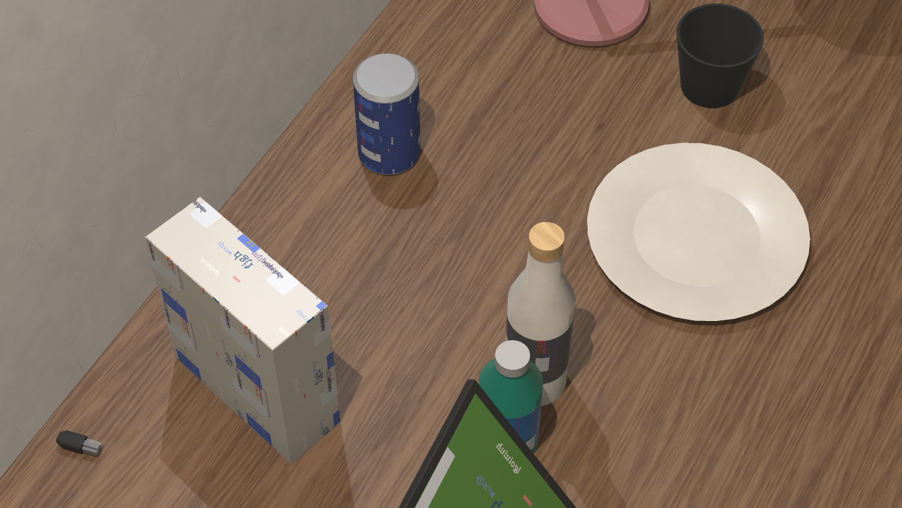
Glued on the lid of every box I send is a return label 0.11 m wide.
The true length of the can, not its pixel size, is 0.13 m.
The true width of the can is 0.06 m.
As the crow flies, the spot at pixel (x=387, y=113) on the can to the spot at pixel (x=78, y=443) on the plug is 0.44 m.
